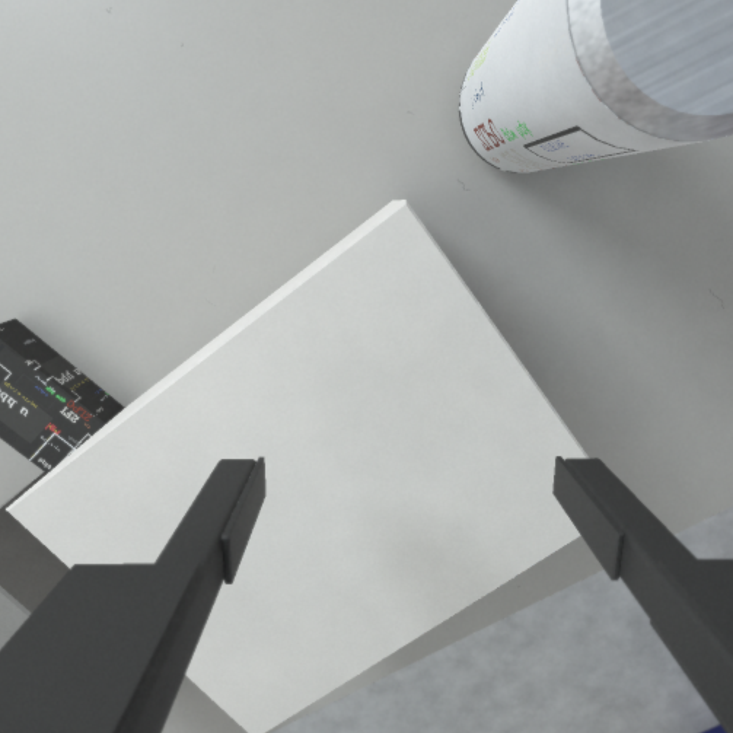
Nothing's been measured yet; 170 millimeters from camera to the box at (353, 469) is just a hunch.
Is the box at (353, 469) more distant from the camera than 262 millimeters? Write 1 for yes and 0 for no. 0
